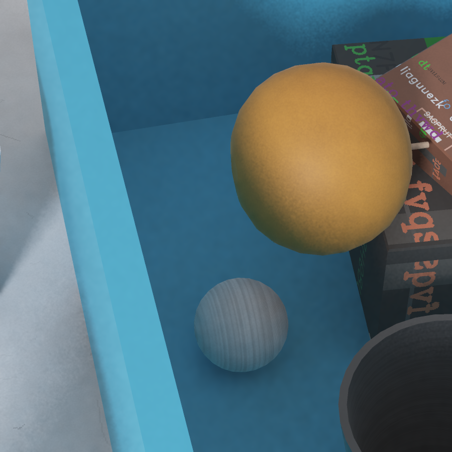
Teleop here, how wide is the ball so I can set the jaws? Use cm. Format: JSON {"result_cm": 3.9}
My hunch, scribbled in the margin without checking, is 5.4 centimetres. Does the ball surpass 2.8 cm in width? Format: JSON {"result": true}
